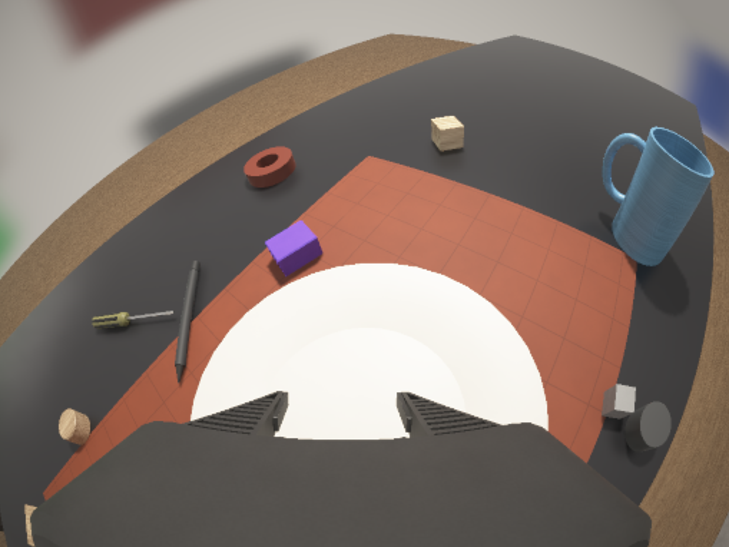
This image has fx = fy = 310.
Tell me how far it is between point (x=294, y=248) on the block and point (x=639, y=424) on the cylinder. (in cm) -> 30.7cm
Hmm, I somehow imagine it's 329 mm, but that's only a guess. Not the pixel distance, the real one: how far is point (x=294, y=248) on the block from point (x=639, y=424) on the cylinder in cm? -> 30.7cm
